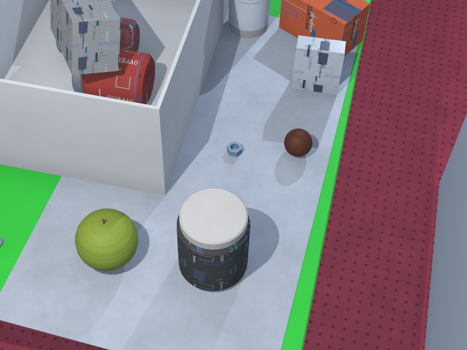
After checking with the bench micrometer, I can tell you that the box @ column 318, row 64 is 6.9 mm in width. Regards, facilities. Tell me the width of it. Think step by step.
6.9 mm can't be right, so I'll go by the picture.
Distance from the camera ≈ 111.7 cm
Endpoints: (294, 61), (341, 68)
Apparent span = √((341 − 294)² + (68 − 61)²) = 48 px
Focal length ≈ 760 px
Physical span = distance from the camera × apparent span / focal length = 111.7 × 48 / 760 = 7.1 cm
